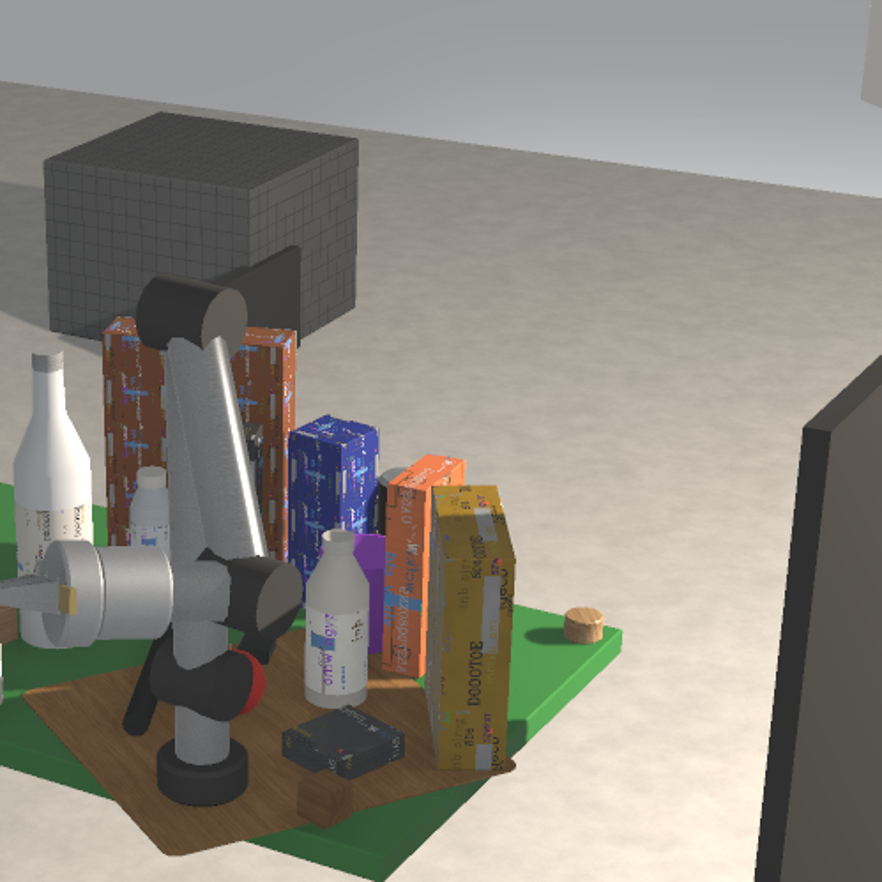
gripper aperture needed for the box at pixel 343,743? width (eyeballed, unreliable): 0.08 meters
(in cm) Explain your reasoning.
Depth: about 220.5 cm
Endpoints: (299, 763), (389, 726)
Span in the image = sqrt((389 - 299)^2 + (763 - 726)^2) = 97 px
Focal length: about 2440 px
Physical span = depth * span in the image / focal length = 220.5 * 97 / 2440 = 8.8 cm
